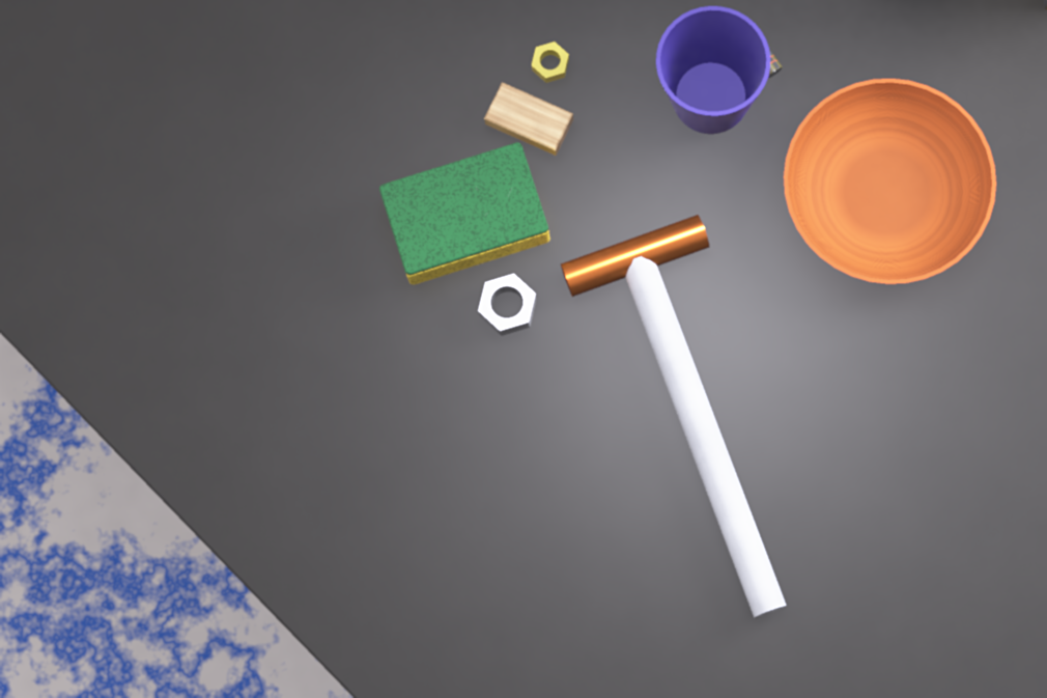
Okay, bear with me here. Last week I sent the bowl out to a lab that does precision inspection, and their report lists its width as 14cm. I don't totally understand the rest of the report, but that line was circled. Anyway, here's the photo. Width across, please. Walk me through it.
Actual span = 14.0 cm (from the question)
Answer: 14.0 cm
